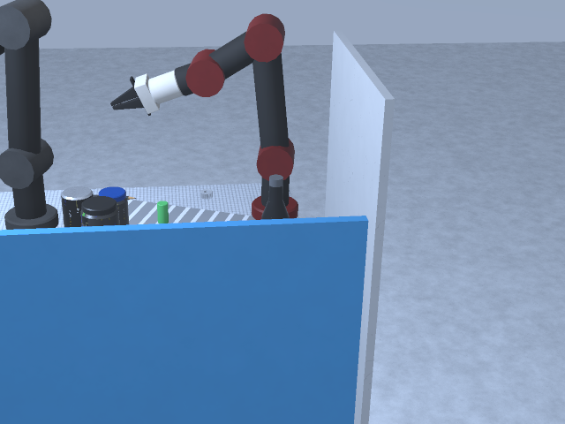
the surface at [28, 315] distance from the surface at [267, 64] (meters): 0.85
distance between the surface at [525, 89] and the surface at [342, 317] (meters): 4.44
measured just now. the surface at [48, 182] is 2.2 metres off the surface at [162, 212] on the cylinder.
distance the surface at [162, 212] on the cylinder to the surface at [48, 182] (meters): 2.2
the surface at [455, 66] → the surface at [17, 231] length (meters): 5.12
